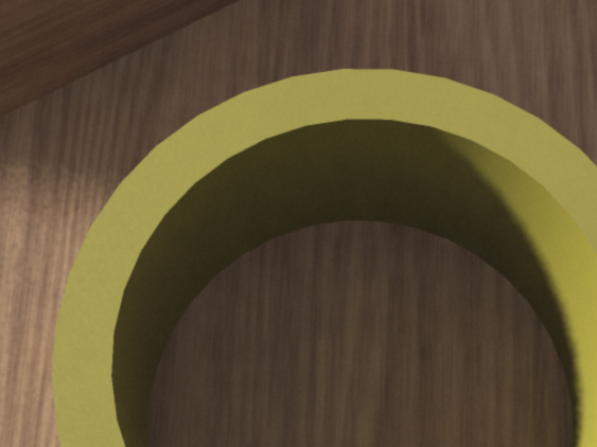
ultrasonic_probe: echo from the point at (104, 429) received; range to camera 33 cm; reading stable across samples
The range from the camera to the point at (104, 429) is 33 cm.
